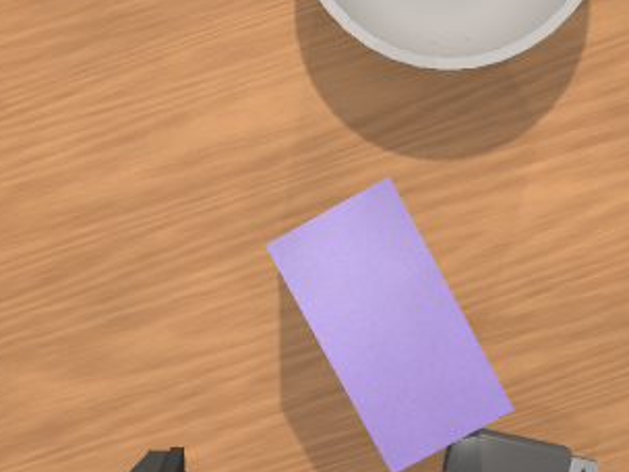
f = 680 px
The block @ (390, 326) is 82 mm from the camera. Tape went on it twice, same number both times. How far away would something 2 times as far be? 164 mm.
